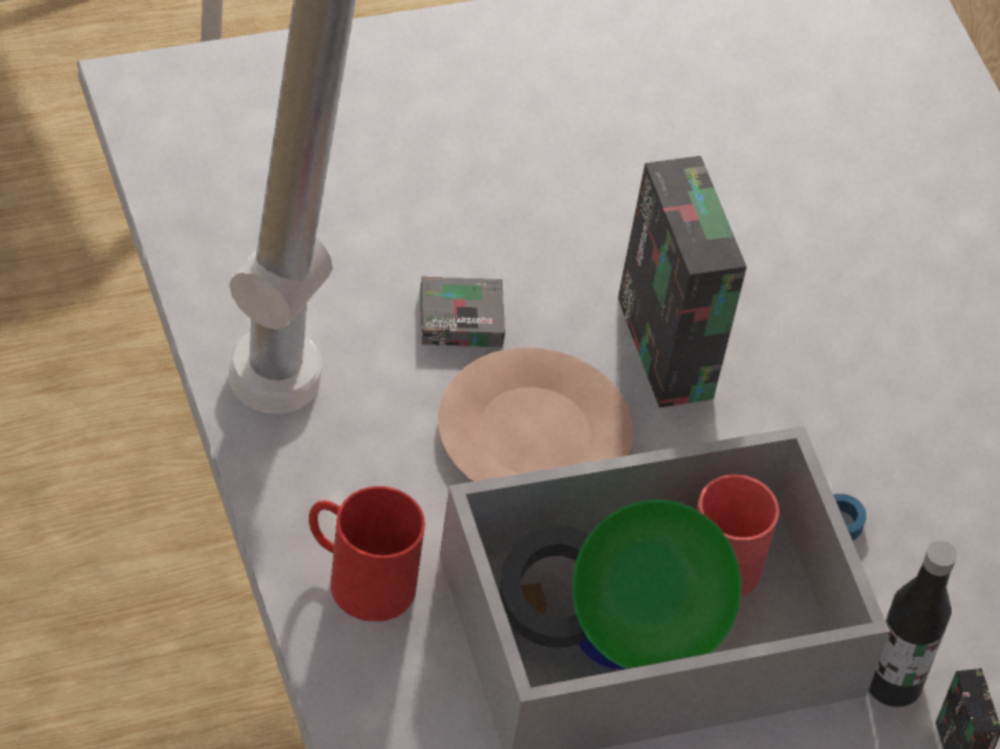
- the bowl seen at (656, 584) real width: 0.17 m
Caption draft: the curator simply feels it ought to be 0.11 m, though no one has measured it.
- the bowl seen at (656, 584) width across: 0.17 m
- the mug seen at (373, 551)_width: 0.1 m
